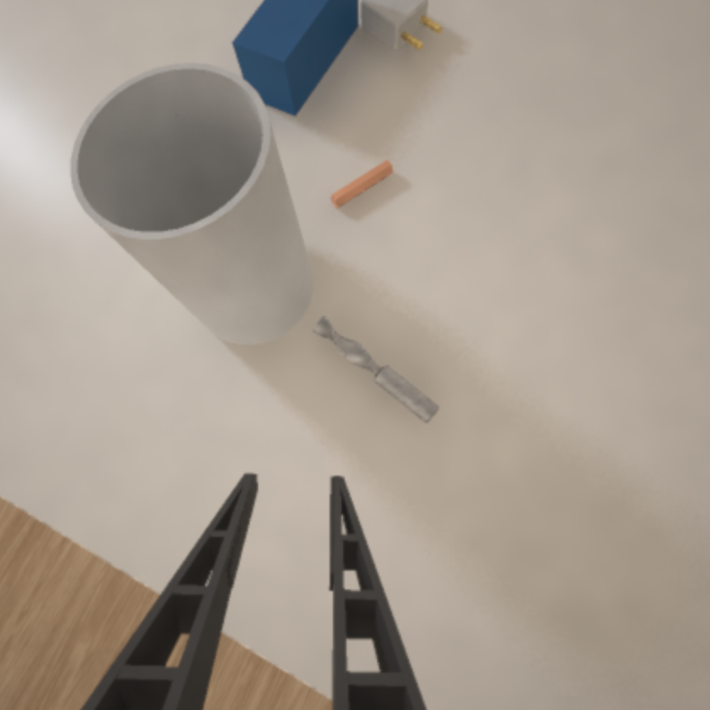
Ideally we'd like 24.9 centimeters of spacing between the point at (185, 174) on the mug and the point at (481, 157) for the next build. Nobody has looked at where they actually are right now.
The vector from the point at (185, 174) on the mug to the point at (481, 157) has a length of 19.2 centimeters.
